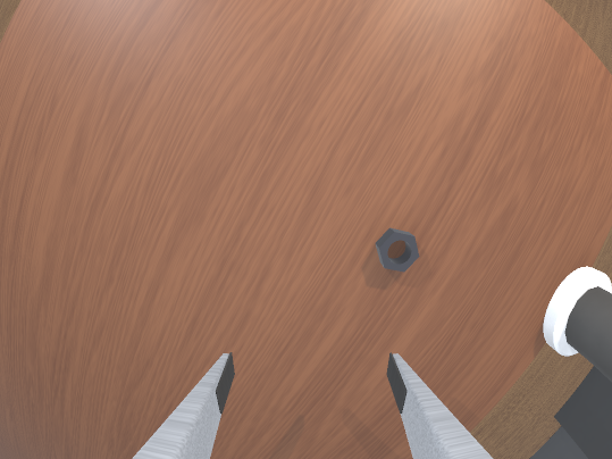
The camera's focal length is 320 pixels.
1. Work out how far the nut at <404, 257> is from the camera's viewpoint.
212 mm
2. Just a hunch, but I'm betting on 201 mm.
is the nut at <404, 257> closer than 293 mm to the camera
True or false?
true
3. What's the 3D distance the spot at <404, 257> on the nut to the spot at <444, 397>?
153 mm
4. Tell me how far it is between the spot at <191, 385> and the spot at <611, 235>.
1877 mm
